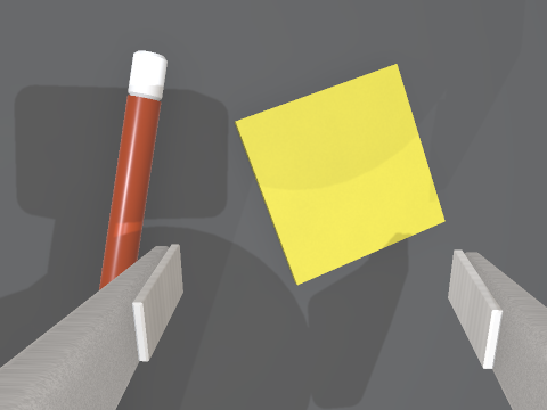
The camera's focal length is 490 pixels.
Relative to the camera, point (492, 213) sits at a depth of 172 mm.
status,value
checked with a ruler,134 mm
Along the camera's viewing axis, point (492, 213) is 134 mm out.
